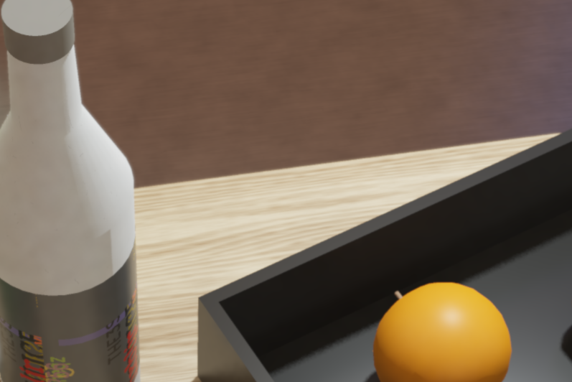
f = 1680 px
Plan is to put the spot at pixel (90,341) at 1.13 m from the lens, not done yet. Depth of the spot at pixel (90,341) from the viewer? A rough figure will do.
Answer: 0.83 m
